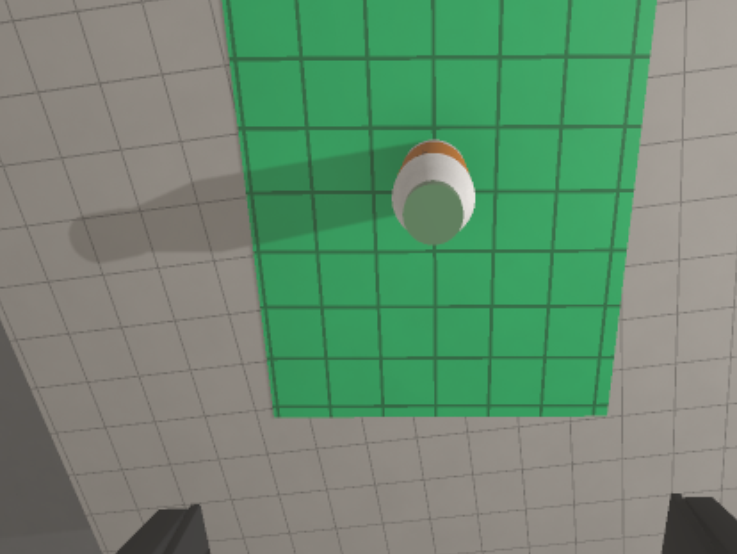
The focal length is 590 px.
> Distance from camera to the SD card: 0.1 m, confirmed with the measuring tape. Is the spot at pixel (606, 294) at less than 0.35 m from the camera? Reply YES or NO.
NO
